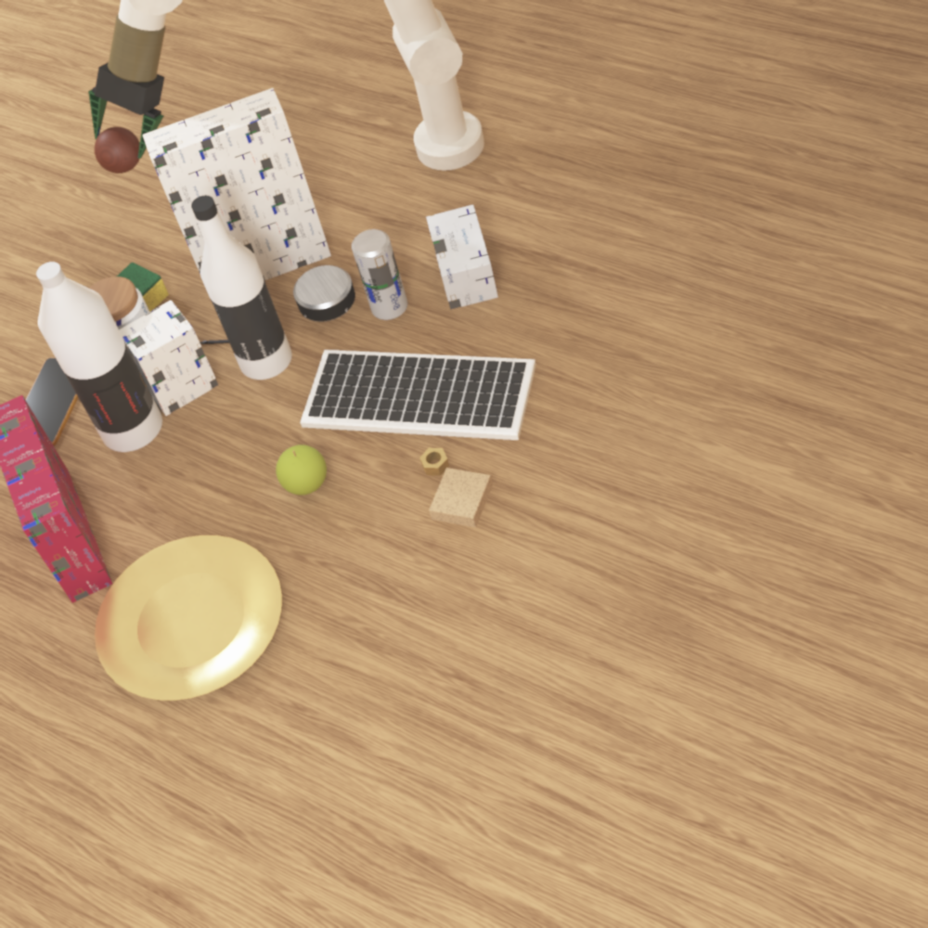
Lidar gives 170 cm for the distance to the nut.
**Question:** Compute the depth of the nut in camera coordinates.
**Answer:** 170 cm

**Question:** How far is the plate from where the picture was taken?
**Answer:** 165 cm

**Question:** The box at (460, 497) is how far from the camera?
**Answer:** 166 cm

